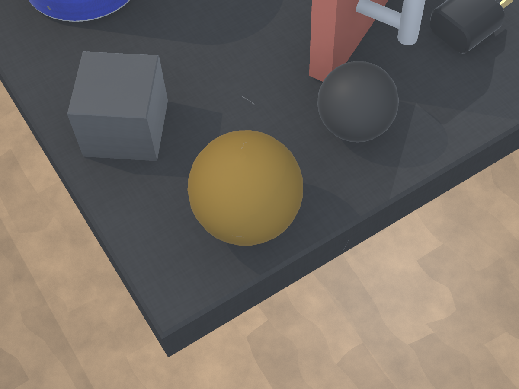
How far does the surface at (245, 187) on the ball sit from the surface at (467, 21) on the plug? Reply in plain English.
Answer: About 7 inches, straight-line.
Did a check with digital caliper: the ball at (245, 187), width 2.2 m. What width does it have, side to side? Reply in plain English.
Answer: That 2.2 m doesn't fit this picture. I'd estimate 2.2 inches.
